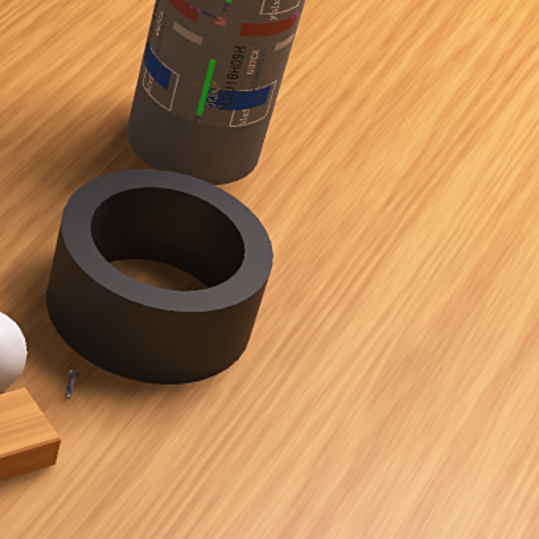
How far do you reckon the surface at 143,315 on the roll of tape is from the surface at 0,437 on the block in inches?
3.6 inches

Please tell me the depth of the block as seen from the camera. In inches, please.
32.1 inches

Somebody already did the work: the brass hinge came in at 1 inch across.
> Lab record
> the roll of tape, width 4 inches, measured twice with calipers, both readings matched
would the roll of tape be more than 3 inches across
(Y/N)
Y

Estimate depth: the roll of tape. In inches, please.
34.1 inches

